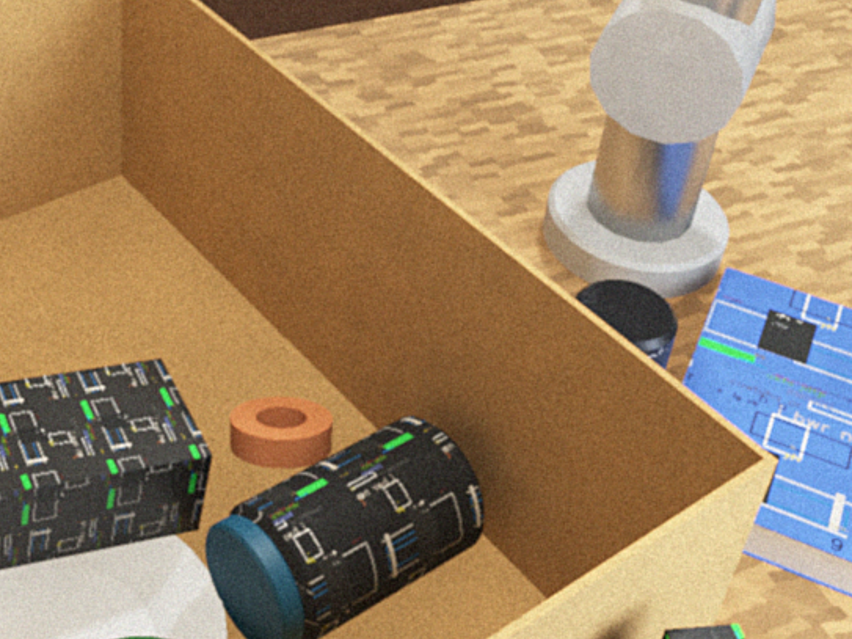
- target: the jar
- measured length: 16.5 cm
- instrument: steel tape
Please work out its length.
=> 16.5 cm
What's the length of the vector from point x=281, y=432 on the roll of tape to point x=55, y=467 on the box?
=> 13.8 cm
